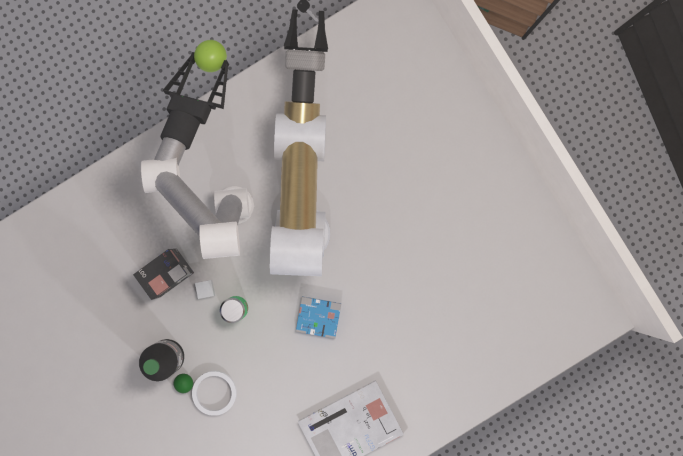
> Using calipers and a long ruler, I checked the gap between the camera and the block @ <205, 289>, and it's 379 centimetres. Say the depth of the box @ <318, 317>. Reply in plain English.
380 centimetres from the camera.
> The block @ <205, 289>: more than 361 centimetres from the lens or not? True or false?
True.
